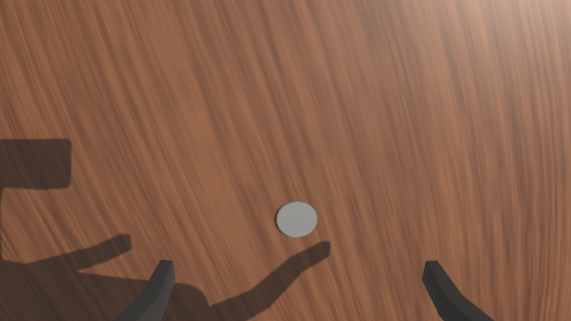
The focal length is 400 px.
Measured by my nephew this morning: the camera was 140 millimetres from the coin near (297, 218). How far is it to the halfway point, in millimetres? 70 millimetres.
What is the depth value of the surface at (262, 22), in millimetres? 118 millimetres.
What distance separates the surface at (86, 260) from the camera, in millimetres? 150 millimetres.
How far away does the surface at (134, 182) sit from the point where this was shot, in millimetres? 137 millimetres.
